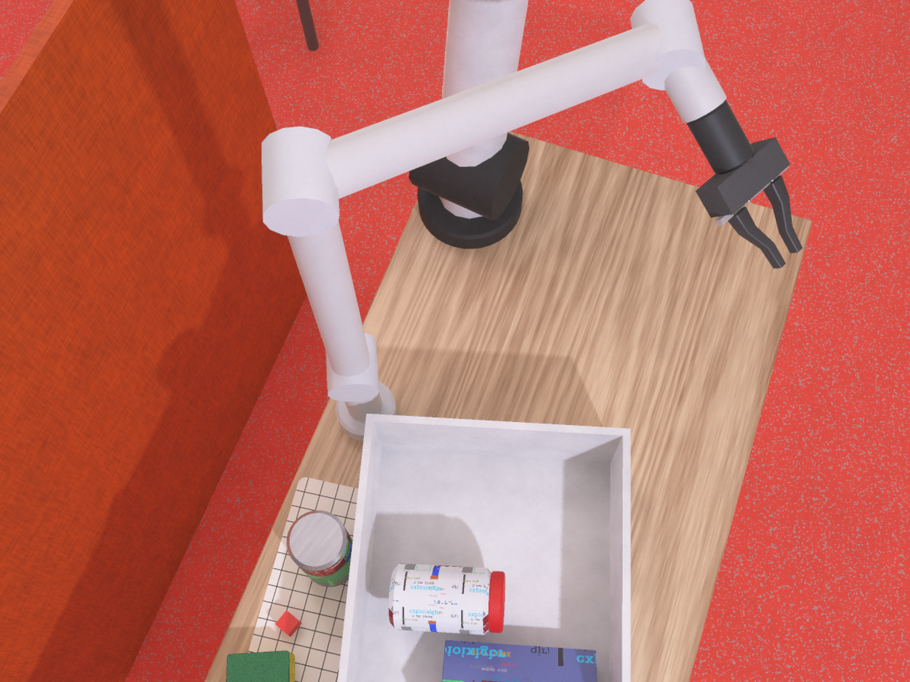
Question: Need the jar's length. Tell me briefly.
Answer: The longest visible dimension of the jar is 4.9 inches.

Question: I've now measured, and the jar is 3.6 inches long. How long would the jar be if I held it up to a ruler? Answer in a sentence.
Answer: The span of the jar along its longest direction is 3.6 inches.

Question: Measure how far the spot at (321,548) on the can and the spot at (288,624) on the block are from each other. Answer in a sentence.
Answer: A string stretched from the spot at (321,548) on the can to the spot at (288,624) on the block would measure 3.8 inches.

